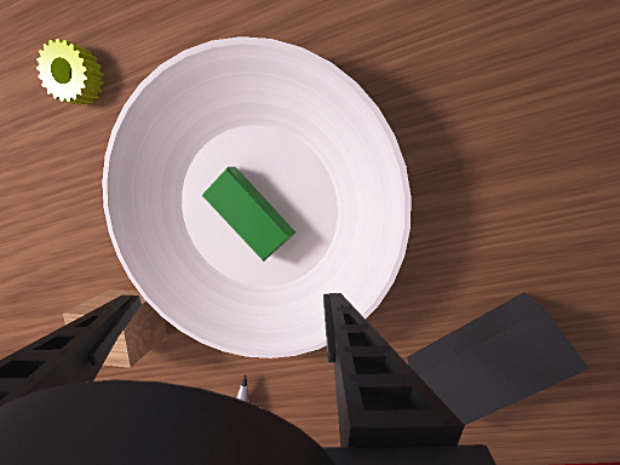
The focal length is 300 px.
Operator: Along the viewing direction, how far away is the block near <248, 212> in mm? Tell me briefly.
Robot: Roughly 172 millimeters from the viewpoint.
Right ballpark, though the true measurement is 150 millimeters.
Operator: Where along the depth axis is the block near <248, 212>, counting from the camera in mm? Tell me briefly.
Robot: 150 millimeters.
